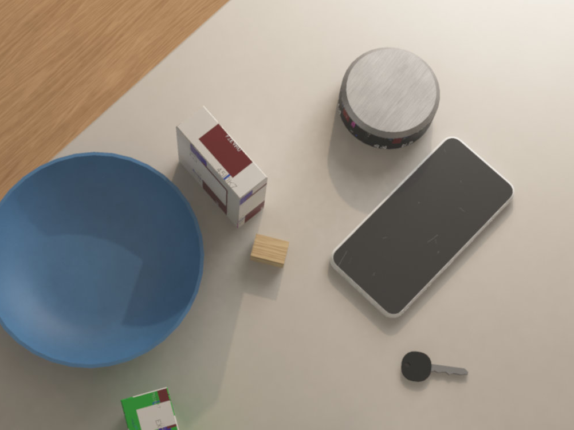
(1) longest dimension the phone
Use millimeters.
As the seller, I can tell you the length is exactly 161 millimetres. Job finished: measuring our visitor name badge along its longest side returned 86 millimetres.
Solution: 161 millimetres
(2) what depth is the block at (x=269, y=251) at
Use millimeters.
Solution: 984 millimetres
